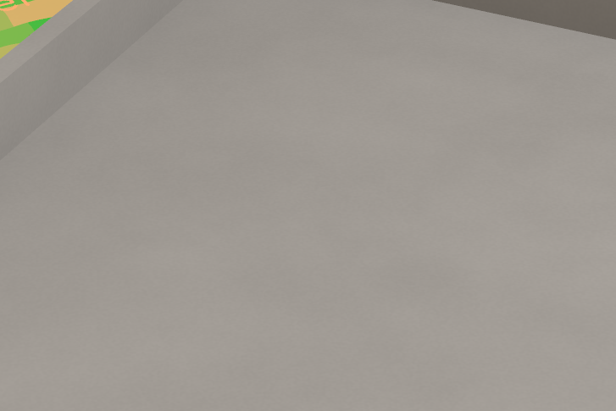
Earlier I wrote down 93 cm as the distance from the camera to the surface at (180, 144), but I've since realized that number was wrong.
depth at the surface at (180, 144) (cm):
45.7
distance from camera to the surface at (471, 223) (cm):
43.1
